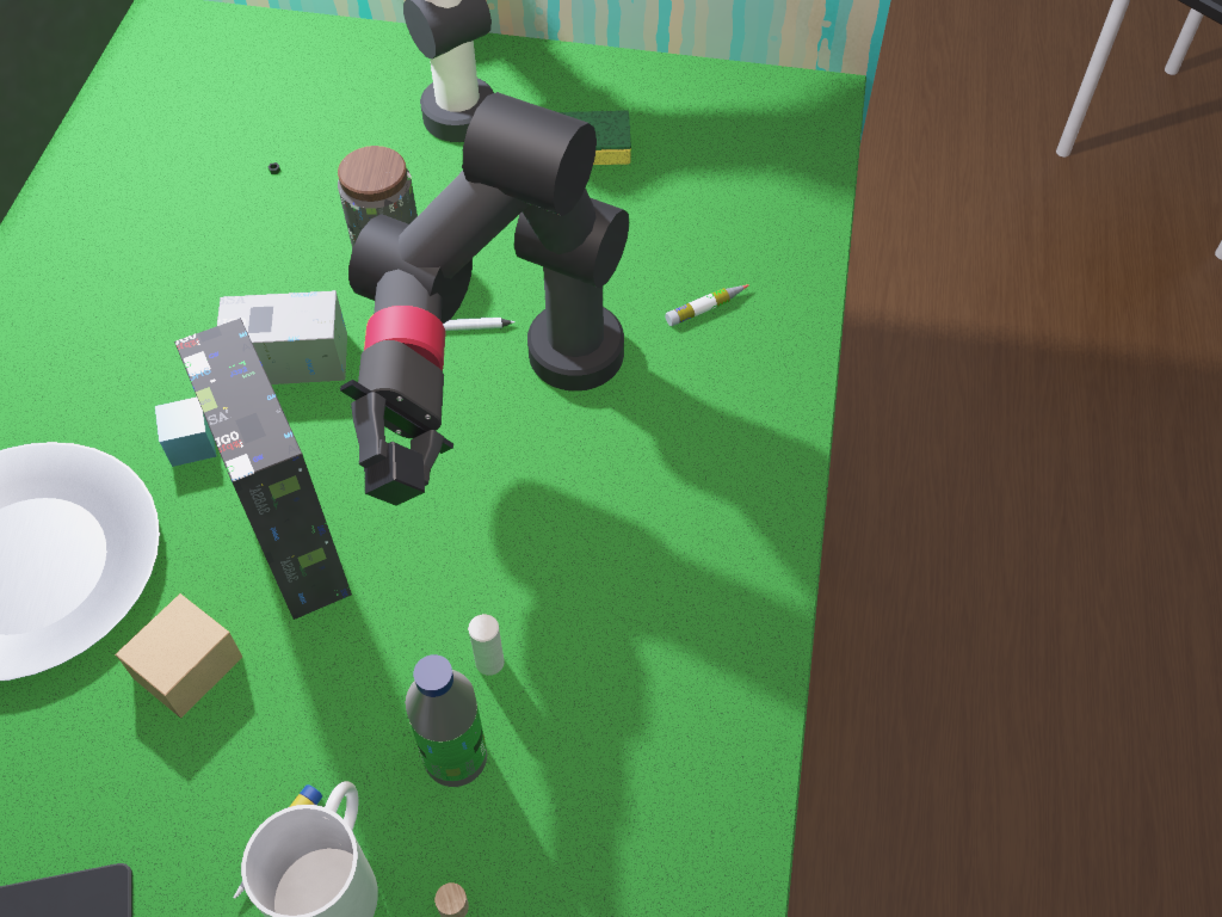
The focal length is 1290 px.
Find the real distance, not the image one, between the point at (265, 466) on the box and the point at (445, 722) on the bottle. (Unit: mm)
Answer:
Straight line: 250 millimetres.
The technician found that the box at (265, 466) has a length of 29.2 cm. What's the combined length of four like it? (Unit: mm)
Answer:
Going by the figure you gave, it's 1168 millimetres.
